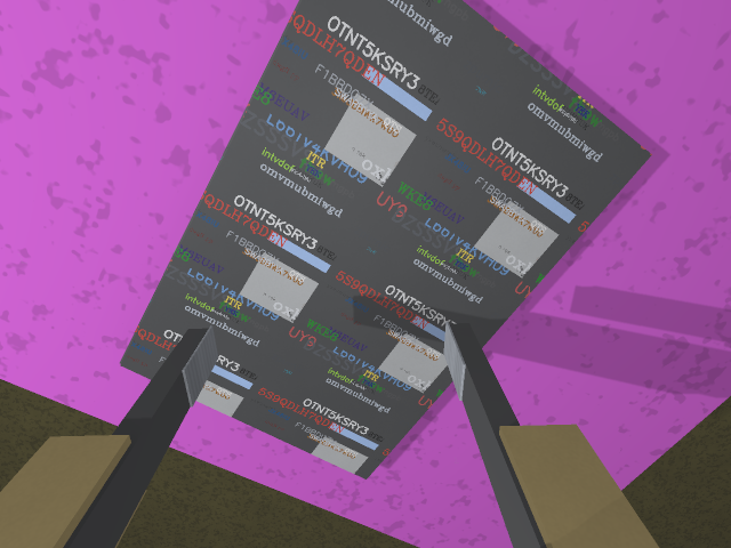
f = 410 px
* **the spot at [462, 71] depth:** 15 centimeters
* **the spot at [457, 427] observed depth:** 22 centimeters
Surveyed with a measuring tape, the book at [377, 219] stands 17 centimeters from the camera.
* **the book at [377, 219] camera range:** 17 centimeters
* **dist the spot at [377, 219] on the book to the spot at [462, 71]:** 6 centimeters
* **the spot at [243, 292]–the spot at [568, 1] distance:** 17 centimeters
